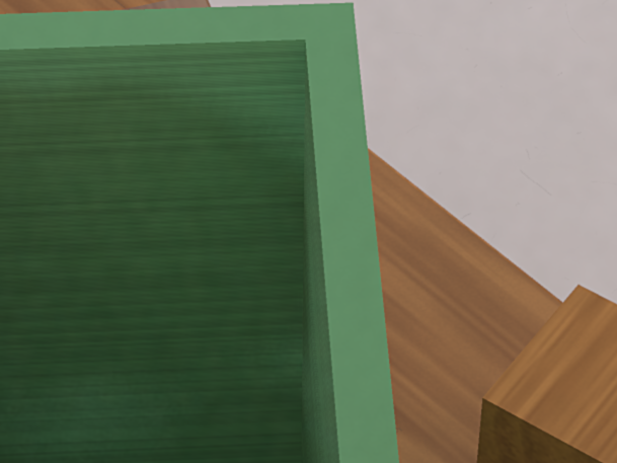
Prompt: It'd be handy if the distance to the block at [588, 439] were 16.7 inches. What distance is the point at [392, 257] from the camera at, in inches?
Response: 26.3 inches.

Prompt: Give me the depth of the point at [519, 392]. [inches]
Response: Estimated at 22.6 inches.

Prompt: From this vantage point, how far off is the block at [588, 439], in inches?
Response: The block at [588, 439] sits about 22.3 inches away.

